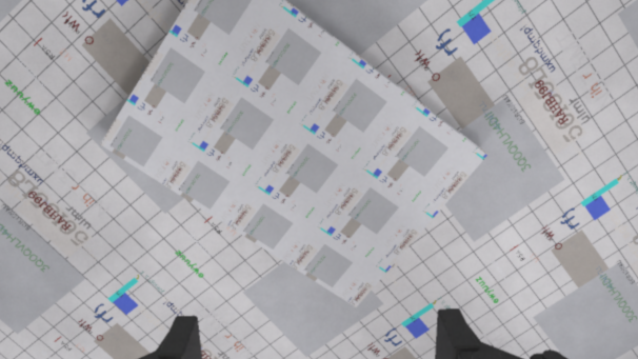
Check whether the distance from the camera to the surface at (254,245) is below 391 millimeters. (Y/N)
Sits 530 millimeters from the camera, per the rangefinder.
N
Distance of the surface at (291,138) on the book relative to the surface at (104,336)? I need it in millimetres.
317 millimeters
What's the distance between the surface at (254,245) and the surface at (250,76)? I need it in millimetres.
181 millimeters
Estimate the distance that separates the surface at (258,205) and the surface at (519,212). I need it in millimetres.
270 millimeters
